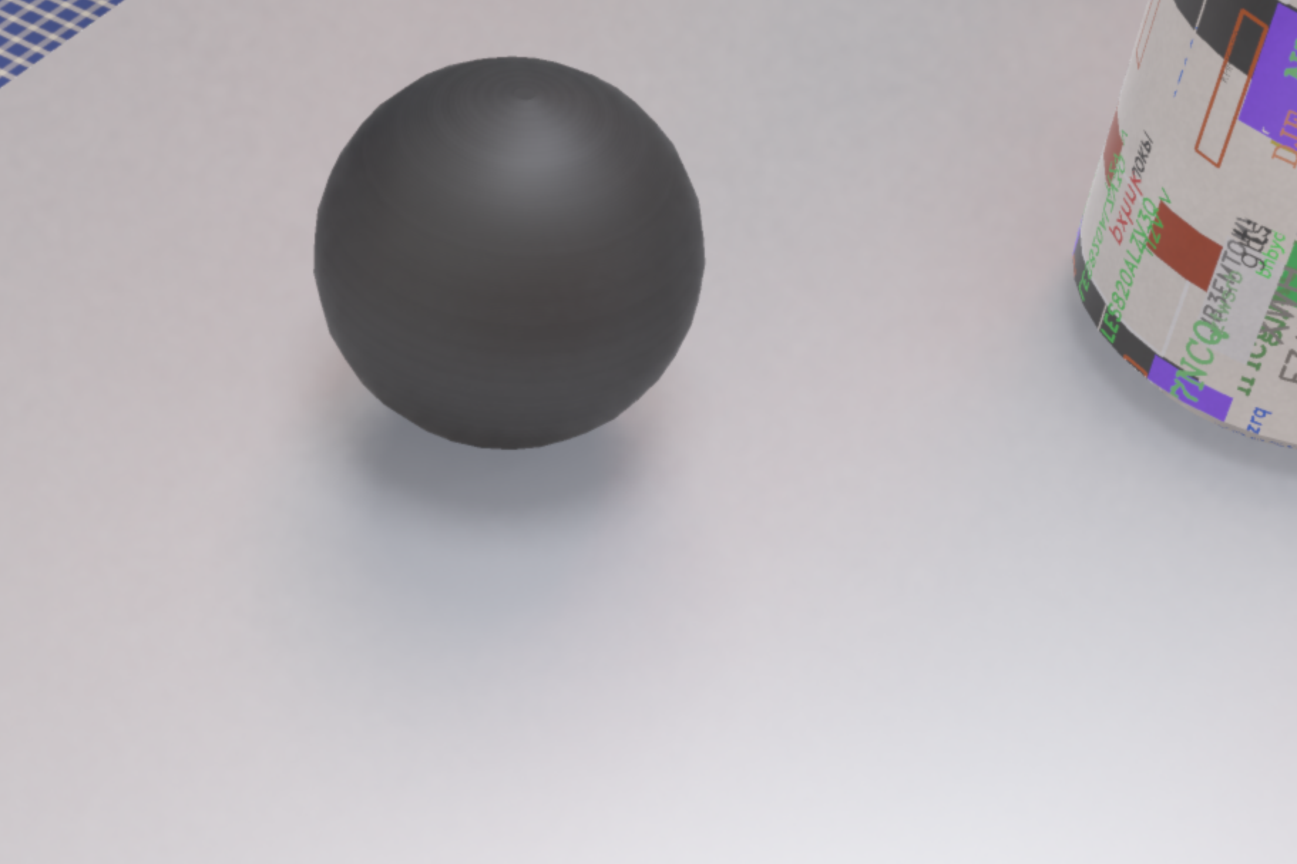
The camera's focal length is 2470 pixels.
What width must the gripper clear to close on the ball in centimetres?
The ball has a width of 4.6 cm.
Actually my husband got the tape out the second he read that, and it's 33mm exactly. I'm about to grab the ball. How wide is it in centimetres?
The width of the ball is 3.3 cm.
